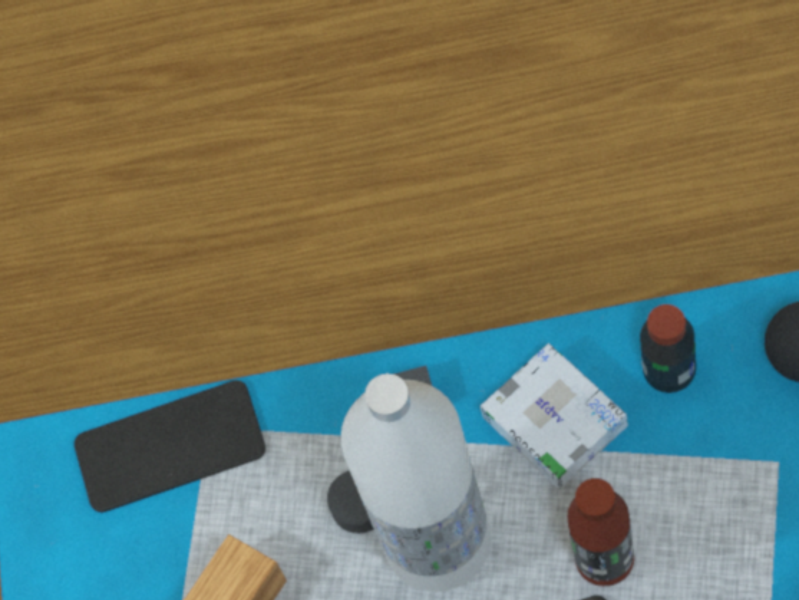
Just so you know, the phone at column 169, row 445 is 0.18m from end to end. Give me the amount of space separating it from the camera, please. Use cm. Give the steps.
Physical span ≈ 18.0 cm (your figure)
Edge pixels: (81, 476), (255, 416)
Span in the image = √((255 - 81)² + (476 - 416)²) = 184 px
Focal length ≈ 2380 px
Depth = focal length · physical span / span in the image = 2380 · 18.0 / 184 = 232.8 cm
